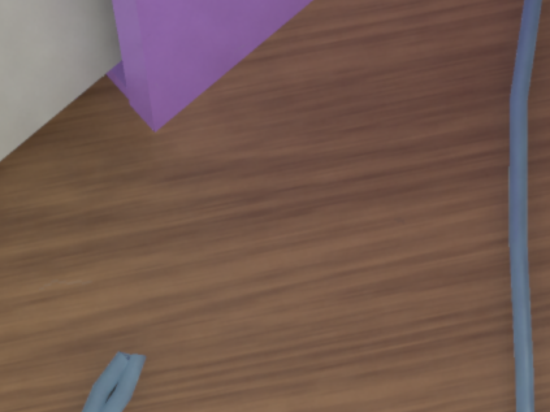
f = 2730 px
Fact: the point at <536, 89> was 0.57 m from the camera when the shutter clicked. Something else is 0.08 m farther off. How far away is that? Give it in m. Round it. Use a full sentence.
Going by the figure you gave, it's 0.65 m.
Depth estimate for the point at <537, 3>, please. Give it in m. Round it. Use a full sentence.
Relative to the camera, the point at <537, 3> sits at a depth of 0.57 m.
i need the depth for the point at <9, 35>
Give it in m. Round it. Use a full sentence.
The depth at the point at <9, 35> is 0.5 m.
